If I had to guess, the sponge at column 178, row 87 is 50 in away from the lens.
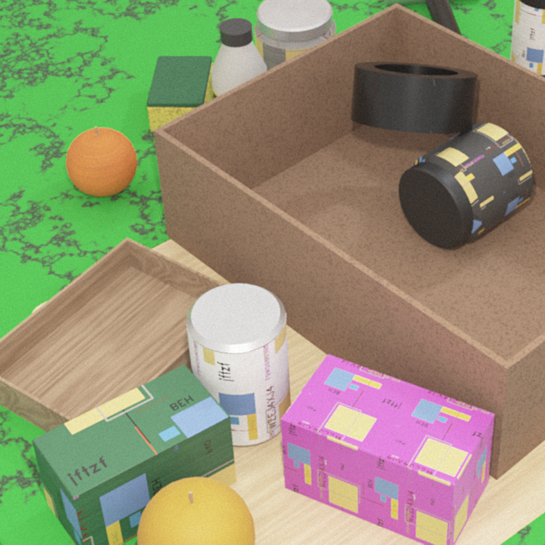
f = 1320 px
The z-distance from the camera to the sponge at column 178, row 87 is 52 in.
